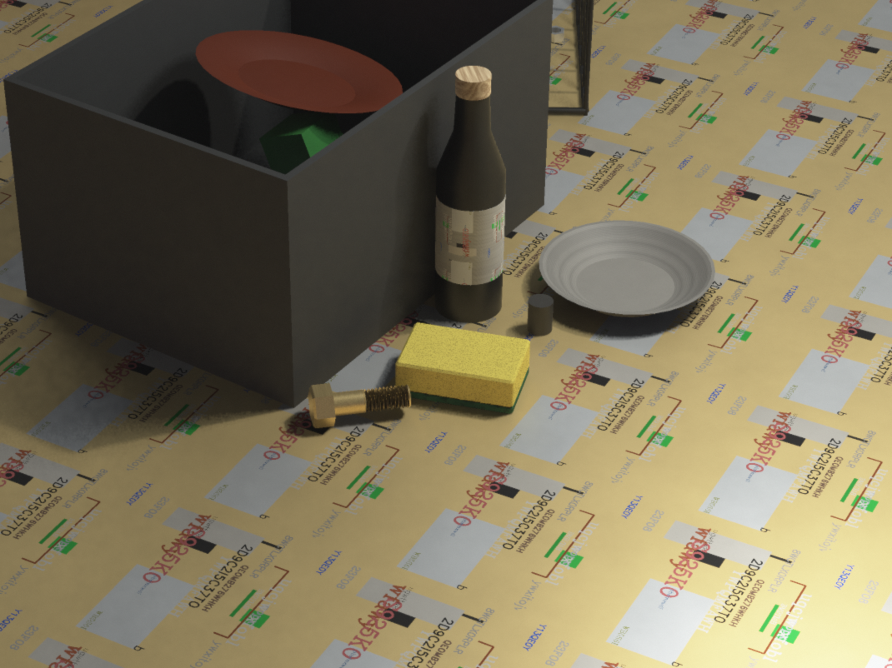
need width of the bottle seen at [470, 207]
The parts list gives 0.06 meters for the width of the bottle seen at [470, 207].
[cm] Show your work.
Real size ≈ 6.0 cm (given)
No estimate is needed, so the answer is 6.0 cm.
